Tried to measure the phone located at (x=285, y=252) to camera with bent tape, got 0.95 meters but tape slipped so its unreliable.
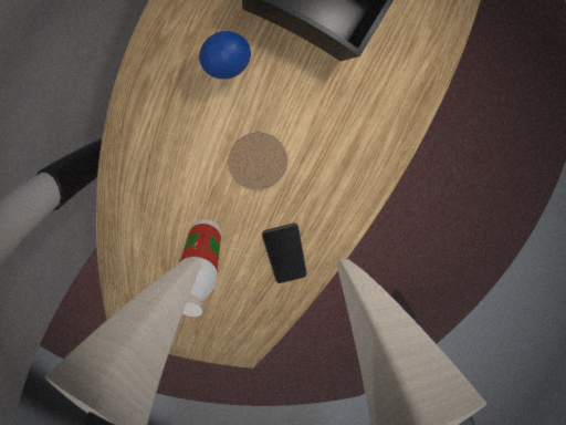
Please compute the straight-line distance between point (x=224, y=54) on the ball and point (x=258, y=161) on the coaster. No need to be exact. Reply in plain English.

About 0.17 meters apart.

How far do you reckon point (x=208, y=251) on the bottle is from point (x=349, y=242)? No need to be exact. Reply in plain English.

It's about 0.29 meters.

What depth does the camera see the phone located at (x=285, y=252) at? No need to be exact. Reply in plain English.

Somewhere near 0.44 meters.

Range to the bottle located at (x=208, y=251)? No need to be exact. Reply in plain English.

Estimated at 0.32 meters.

